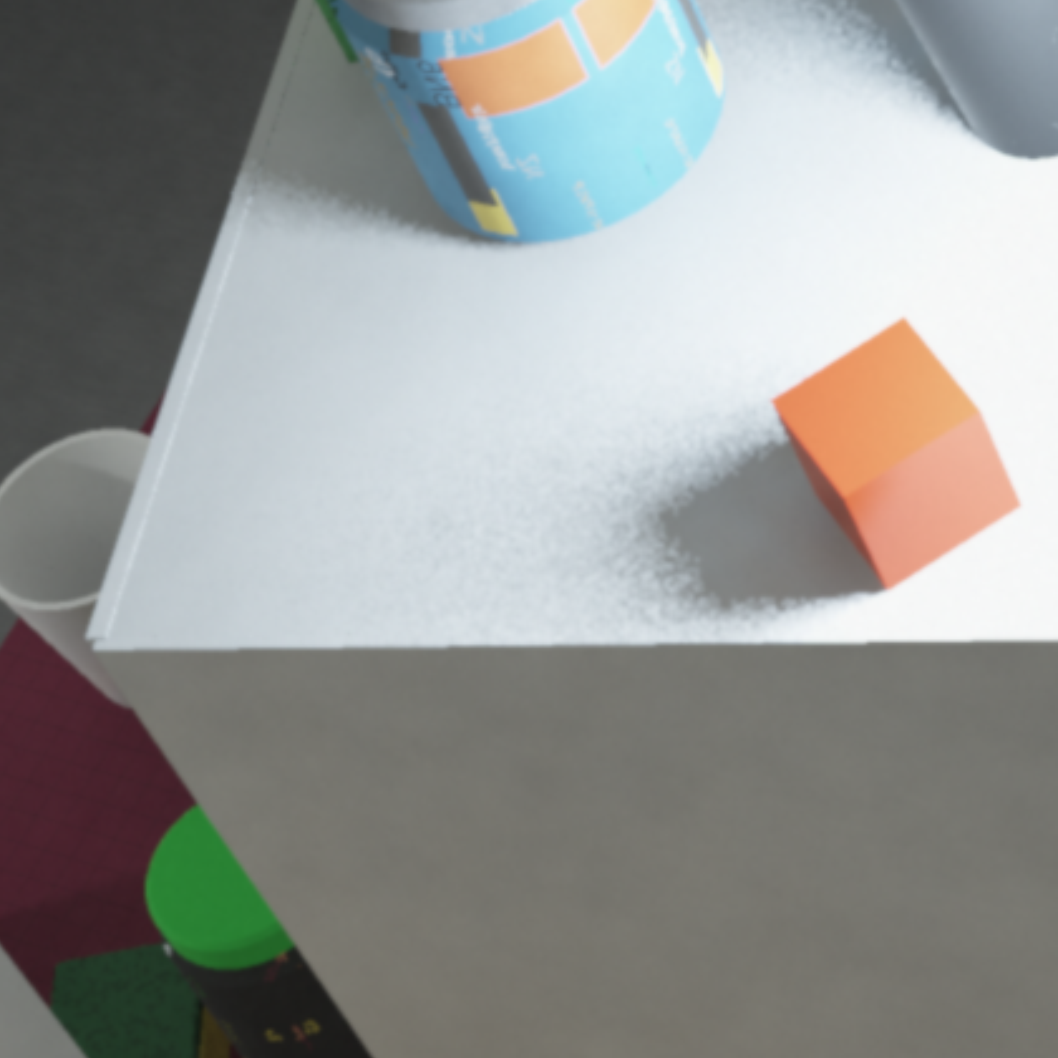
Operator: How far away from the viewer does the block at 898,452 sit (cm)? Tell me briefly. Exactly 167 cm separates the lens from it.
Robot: The camera is 167 cm from the block at 898,452.
